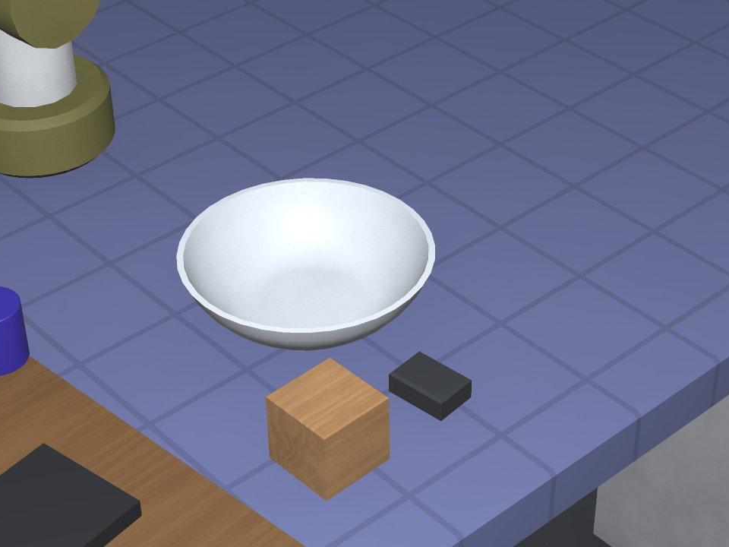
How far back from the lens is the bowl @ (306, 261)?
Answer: Around 80.9cm.
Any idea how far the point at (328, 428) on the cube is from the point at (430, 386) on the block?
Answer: Around 7cm.
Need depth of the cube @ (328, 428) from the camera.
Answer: Around 66.9cm.
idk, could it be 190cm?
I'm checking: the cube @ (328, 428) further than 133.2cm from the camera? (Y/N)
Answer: N.
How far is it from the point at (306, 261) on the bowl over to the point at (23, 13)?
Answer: Around 18.1cm.
